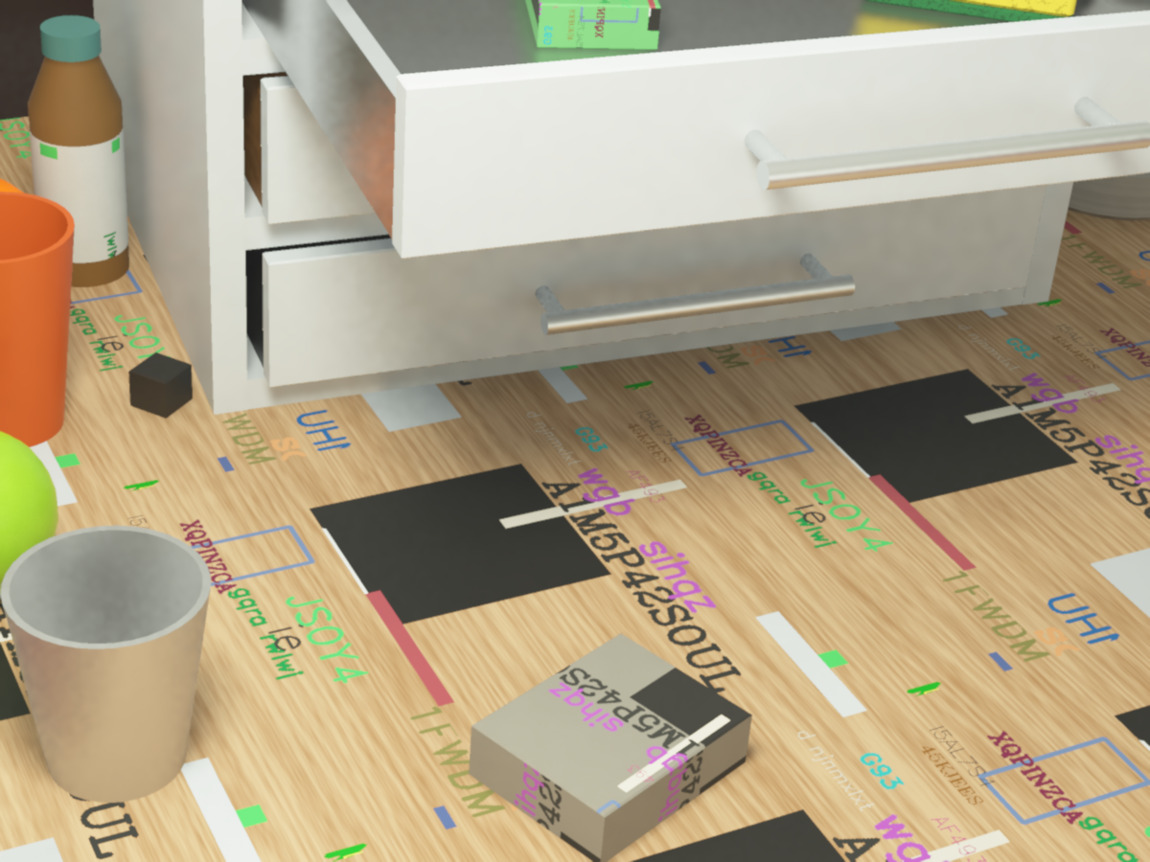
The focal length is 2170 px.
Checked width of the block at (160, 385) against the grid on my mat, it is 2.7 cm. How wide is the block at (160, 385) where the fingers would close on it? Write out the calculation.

Physical span ≈ 2.7 cm (given)
Answer: 2.7 cm
